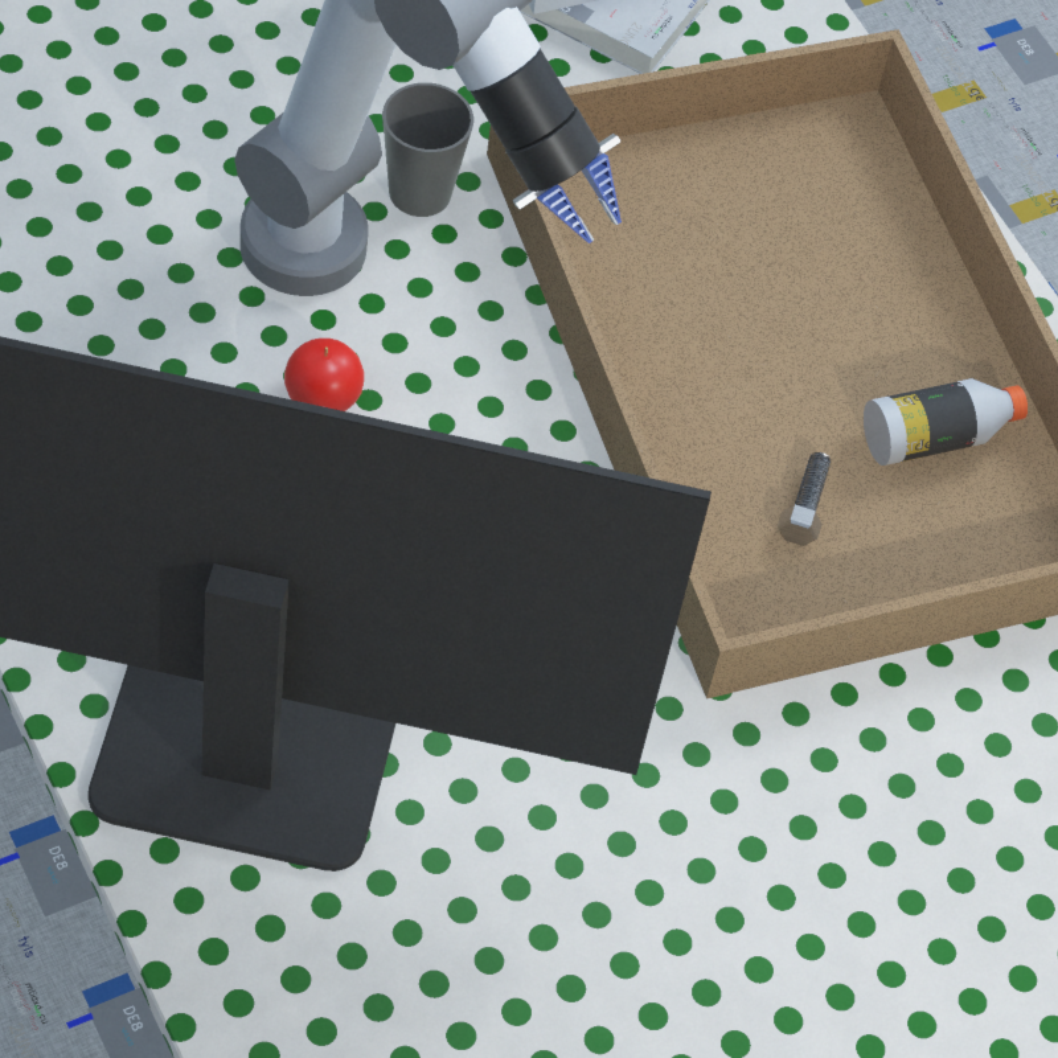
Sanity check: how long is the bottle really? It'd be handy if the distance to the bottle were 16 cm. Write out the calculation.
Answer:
Depth ≈ 259.5 cm
Edges: (865, 435), (1026, 400)
Size in the image = √((1026 − 865)² + (435 − 400)²) = 165 px
Focal length ≈ 2980 px
Actual size = depth × size in the image ÷ focal length = 259.5 × 165 ÷ 2980 = 14.4 cm
